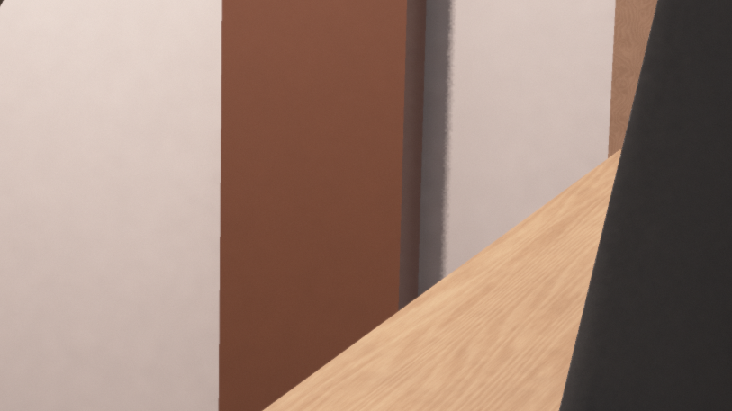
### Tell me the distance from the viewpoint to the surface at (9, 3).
3537 mm

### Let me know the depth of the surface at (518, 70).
3301 mm

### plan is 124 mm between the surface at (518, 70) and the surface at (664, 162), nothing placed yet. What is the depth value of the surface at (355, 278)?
3352 mm

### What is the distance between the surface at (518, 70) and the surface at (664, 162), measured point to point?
2591 mm

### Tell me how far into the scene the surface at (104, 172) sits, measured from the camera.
3554 mm

